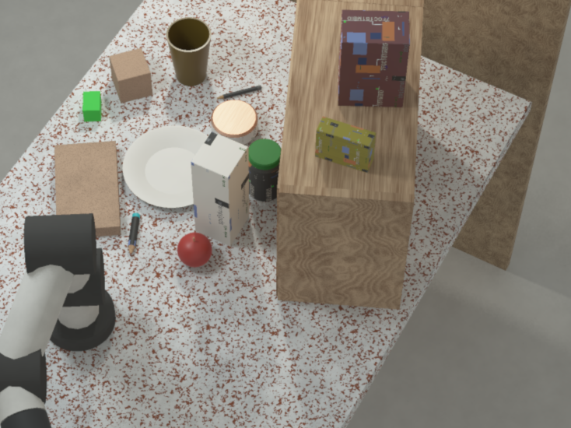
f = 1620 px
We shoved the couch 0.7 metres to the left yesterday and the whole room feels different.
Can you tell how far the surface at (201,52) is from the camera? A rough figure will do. Depth: 2.9 metres.
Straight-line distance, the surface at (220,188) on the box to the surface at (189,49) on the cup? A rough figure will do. About 0.4 metres apart.
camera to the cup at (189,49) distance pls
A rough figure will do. Roughly 3 metres.
